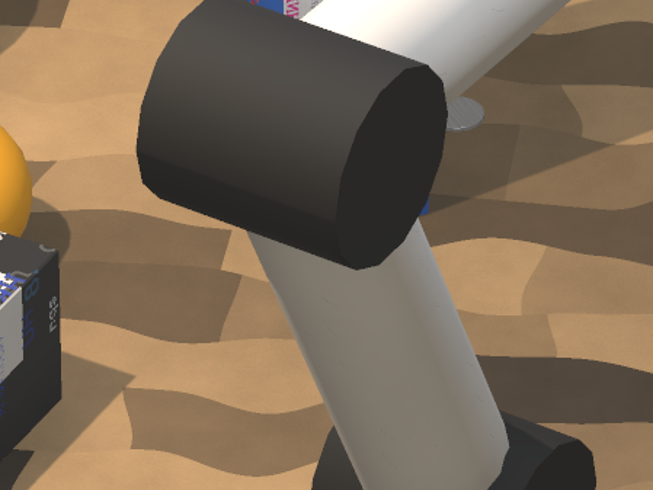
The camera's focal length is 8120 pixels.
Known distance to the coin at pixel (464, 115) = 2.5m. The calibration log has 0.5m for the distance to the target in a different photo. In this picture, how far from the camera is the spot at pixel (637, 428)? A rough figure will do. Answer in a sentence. The range from the camera to the spot at pixel (637, 428) is 2.4m.
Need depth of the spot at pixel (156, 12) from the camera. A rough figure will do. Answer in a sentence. The distance from the camera to the spot at pixel (156, 12) is 2.5m.
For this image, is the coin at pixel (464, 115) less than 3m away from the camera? yes
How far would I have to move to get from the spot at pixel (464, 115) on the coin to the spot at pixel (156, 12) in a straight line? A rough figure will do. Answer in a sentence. A straight line from the spot at pixel (464, 115) on the coin to the spot at pixel (156, 12) would be 0.1m long.
